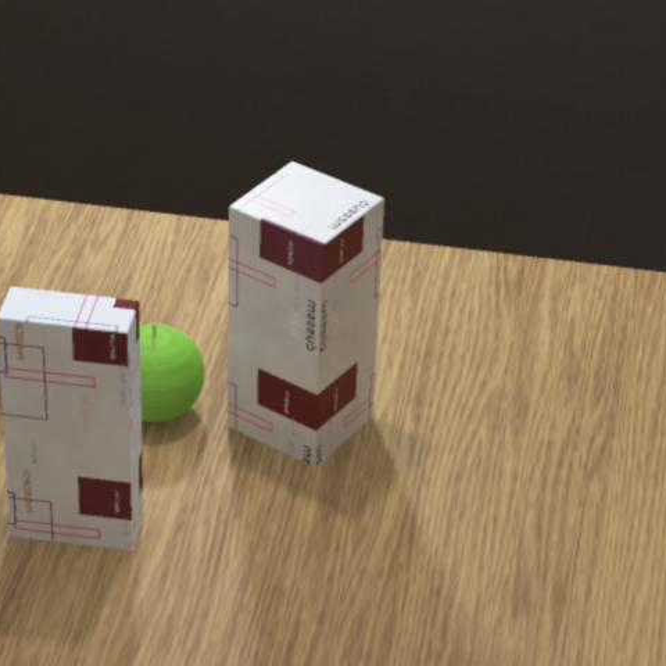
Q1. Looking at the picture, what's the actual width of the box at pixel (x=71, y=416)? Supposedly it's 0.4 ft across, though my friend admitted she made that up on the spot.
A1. 0.3 ft

